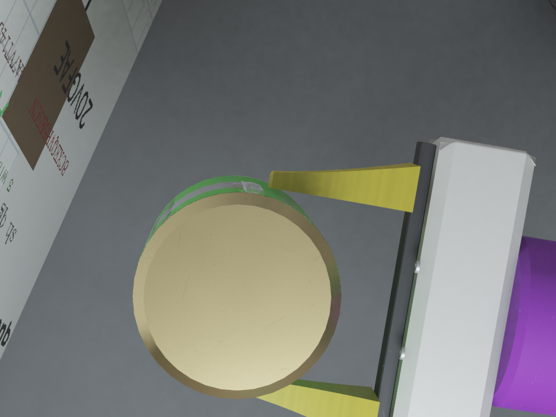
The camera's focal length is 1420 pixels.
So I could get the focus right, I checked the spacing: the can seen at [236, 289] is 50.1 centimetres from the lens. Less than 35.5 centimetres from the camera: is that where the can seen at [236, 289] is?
no
